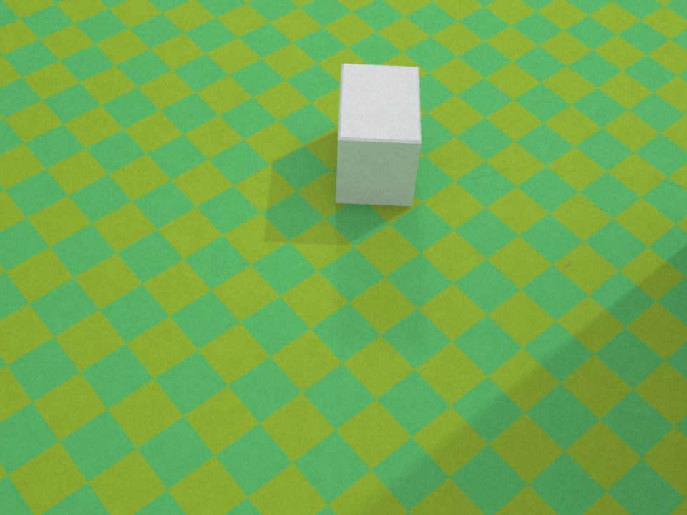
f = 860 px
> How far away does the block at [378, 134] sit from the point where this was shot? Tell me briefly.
In camera coordinates, the block at [378, 134] has a depth of 34.1 cm.
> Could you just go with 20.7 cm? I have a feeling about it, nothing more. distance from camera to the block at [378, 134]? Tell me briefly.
The distance from the camera to the block at [378, 134] is 34.1 cm.
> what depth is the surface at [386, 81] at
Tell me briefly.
The distance from the camera to the surface at [386, 81] is 35.9 cm.
